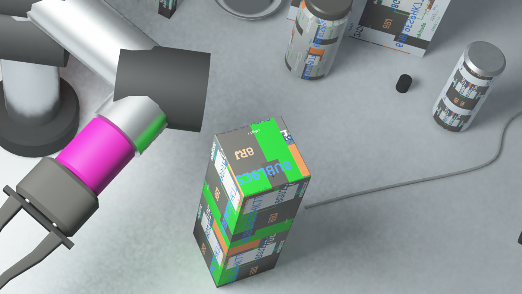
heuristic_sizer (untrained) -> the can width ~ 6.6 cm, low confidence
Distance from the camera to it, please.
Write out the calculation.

True size ≈ 5.2 cm
Opposite edges: (450, 75), (486, 97)
Size in the image = √((486 − 450)² + (97 − 75)²) = 42 px
Focal length ≈ 970 px
Depth = focal length × true size ÷ size in the image = 970 × 5.2 ÷ 42 = 120.1 cm
